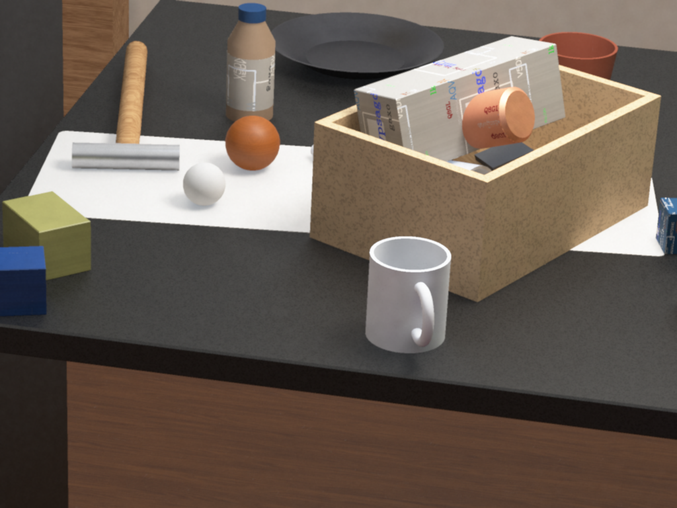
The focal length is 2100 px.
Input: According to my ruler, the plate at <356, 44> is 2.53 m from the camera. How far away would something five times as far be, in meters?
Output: 12.65 m.
